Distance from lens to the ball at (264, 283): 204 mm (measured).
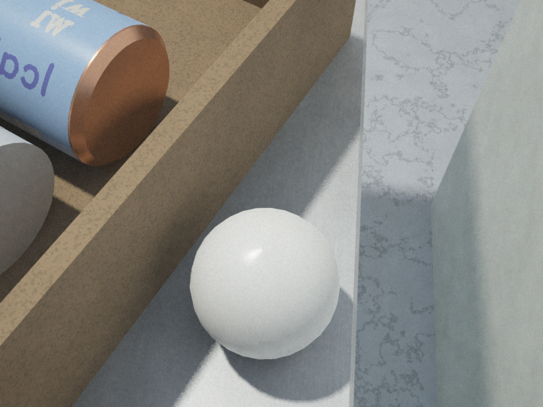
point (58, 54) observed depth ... 239 mm
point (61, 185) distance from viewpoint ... 280 mm
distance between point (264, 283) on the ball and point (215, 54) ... 159 mm
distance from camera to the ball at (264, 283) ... 204 mm
